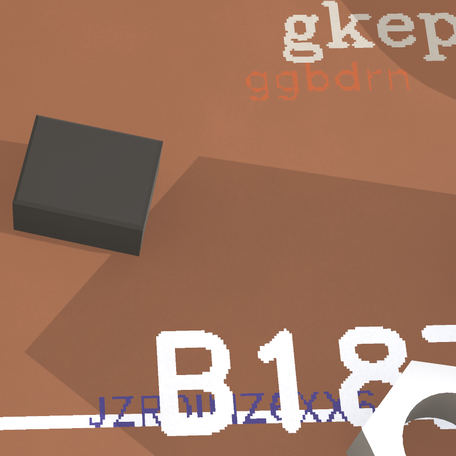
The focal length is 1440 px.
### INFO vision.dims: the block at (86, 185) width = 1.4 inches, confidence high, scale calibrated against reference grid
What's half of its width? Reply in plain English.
It works out to 0.7 inches.

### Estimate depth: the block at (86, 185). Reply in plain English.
15.1 inches from the camera.

